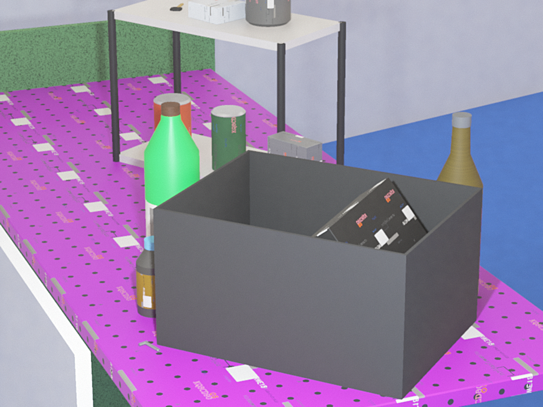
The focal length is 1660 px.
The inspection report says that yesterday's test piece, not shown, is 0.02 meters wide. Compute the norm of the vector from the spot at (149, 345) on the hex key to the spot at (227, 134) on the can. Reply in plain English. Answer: It comes to 0.74 meters.
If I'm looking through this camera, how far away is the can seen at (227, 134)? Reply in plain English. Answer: The can seen at (227, 134) sits about 3.14 meters away.
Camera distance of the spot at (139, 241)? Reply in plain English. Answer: Somewhere near 2.89 meters.
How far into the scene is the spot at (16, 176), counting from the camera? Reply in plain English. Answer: Approximately 3.21 meters.
